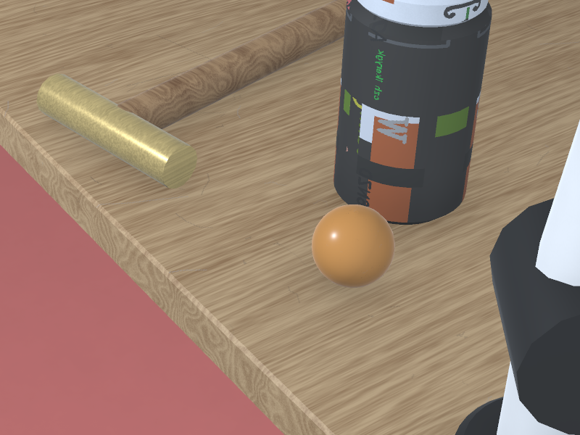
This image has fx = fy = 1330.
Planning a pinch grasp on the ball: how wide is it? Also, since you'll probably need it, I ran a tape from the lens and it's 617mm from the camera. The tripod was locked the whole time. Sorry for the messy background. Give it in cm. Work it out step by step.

Depth ≈ 61.7 cm, as given
Edge pixels: (312, 246), (394, 246)
Size in pixels = 394 − 312 = 82 px
Physical size = depth × size in pixels ÷ focal length = 61.7 × 82 ÷ 1330 = 3.8 cm
